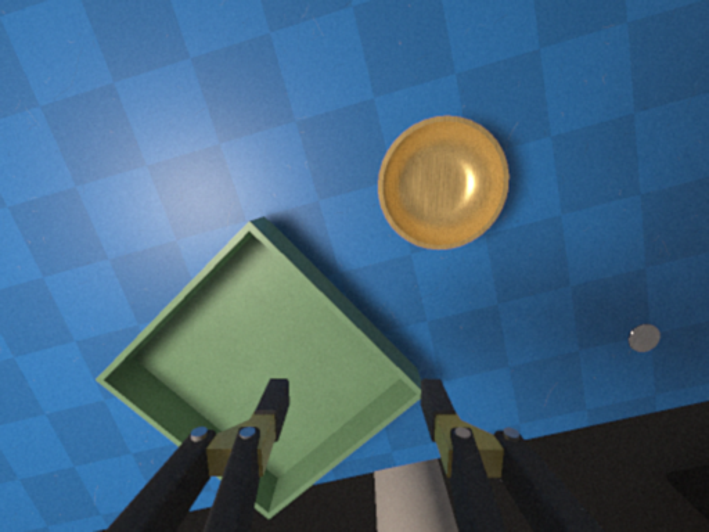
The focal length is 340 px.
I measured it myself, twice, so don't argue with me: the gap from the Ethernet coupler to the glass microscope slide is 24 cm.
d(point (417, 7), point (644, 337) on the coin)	28.6 cm
